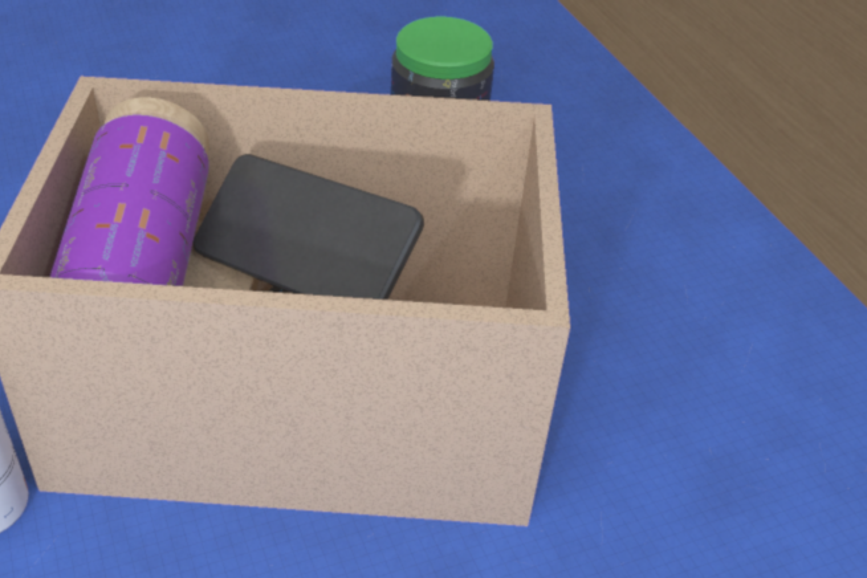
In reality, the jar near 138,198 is 6.7 cm wide.
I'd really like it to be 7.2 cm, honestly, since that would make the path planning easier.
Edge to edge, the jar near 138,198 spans 6.7 cm.
